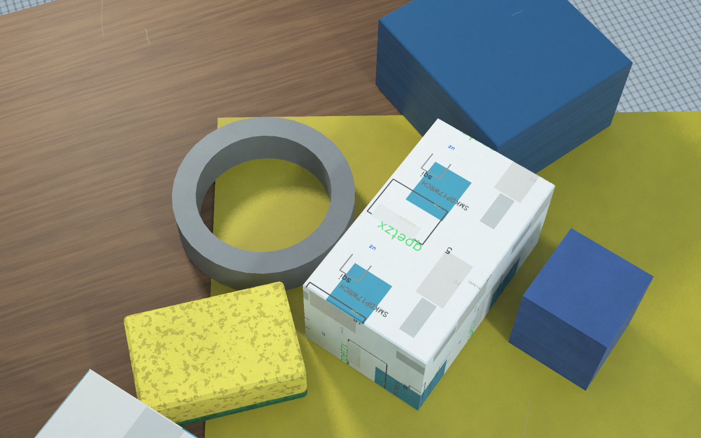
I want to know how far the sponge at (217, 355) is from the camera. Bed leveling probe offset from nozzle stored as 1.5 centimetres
59.4 centimetres, roughly.
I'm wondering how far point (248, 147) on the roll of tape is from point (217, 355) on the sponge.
Roughly 14 centimetres in a straight line.
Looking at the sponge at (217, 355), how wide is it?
Maybe 8.5 centimetres.
